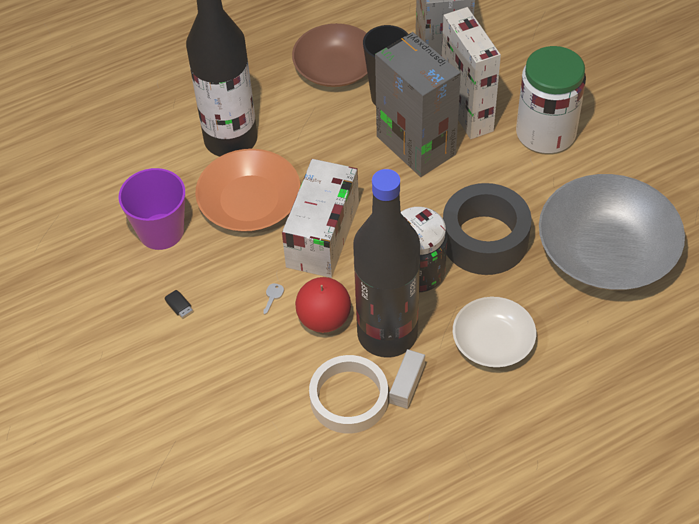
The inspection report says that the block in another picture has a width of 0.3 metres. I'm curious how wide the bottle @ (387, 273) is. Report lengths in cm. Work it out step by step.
Depth ≈ 145.4 cm
Edge pixels: (354, 263), (419, 263)
Span in pixels = 419 - 354 = 65 px
Focal length ≈ 1280 px
Actual span = depth · span in pixels / focal length = 145.4 · 65 / 1280 = 7.4 cm
